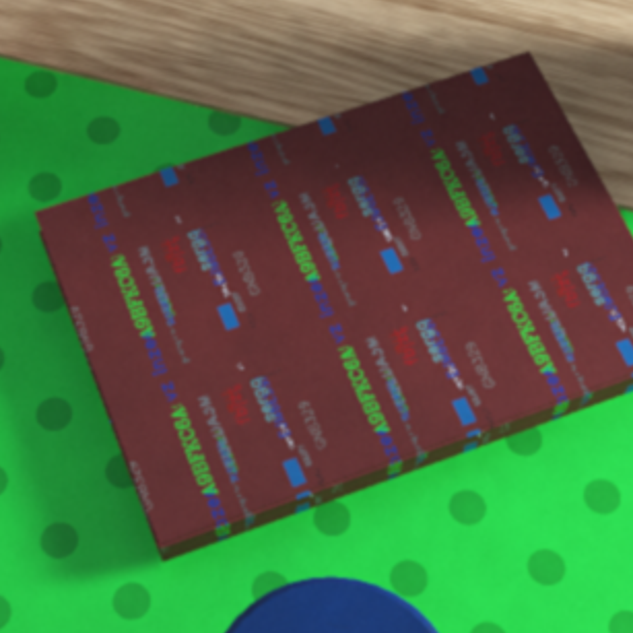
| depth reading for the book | 53.6 cm |
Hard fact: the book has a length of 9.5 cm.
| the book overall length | 9.5 cm |
